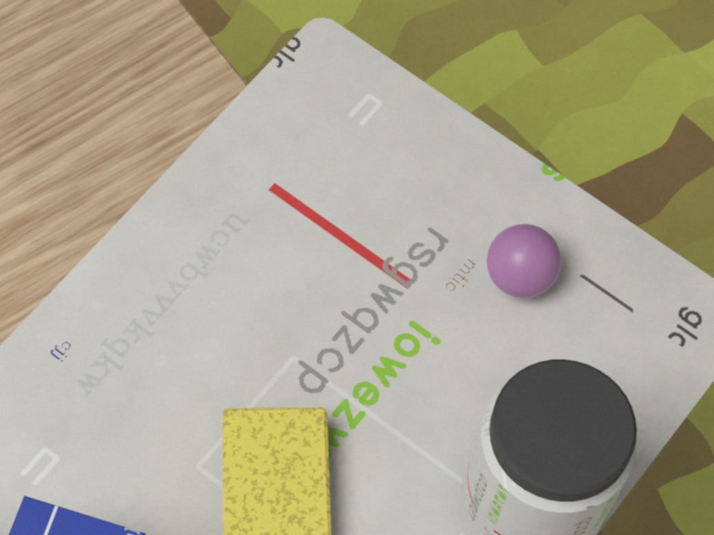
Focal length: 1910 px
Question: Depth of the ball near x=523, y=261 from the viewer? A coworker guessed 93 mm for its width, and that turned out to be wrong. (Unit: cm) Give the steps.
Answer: Actual size ~ 4.2 cm
Endpoints: (486, 261), (561, 261)
Size in the image = 561 - 486 = 75 px
Distance = focal length * actual size / size in the image = 1910 * 4.2 / 75 = 107.0 cm
